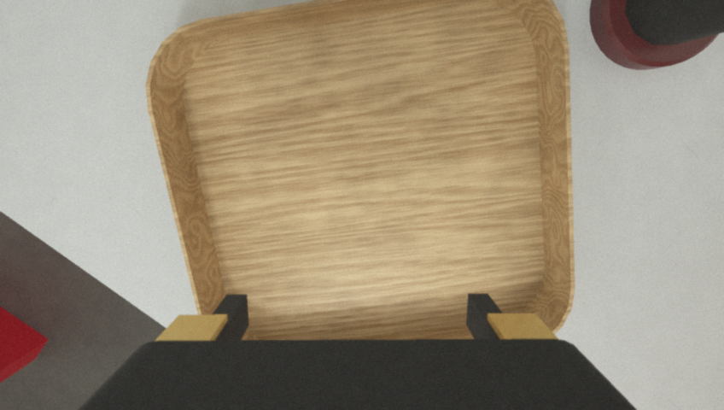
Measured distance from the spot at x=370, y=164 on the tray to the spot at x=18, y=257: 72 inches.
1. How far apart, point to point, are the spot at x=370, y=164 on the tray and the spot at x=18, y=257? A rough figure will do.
72 inches
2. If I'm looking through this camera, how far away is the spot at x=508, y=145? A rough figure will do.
14 inches
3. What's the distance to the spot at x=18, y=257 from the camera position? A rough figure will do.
60 inches
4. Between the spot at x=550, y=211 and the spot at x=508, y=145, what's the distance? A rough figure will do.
3 inches
